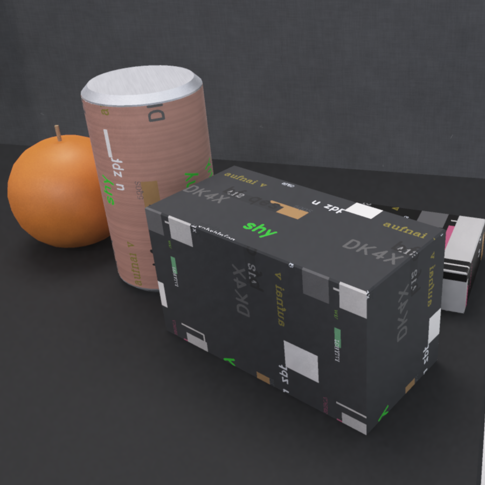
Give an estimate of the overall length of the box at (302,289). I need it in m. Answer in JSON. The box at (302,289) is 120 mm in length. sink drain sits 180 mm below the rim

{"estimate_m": 0.12}

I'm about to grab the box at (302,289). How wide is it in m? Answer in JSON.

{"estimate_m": 0.078}

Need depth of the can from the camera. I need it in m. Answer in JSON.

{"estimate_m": 0.286}

